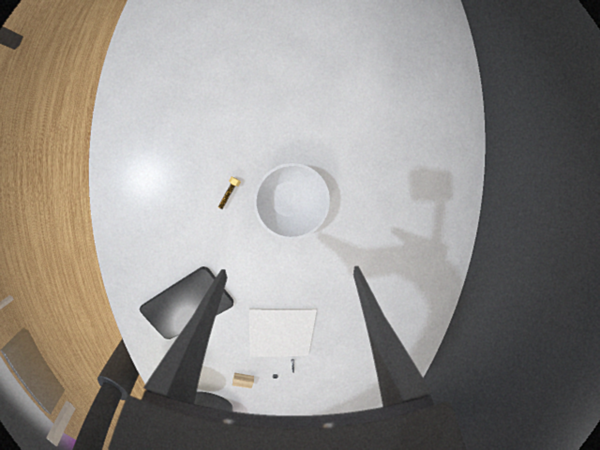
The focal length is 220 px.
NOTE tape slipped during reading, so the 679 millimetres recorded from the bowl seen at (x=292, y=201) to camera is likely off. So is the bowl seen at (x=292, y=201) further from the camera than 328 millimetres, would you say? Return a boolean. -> False
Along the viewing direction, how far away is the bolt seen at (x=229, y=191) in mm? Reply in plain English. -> The distance between the lens and the bolt seen at (x=229, y=191) is 259 millimetres.
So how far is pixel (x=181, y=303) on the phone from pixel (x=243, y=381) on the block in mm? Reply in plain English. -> The 3D distance between pixel (x=181, y=303) on the phone and pixel (x=243, y=381) on the block comes to 186 millimetres.
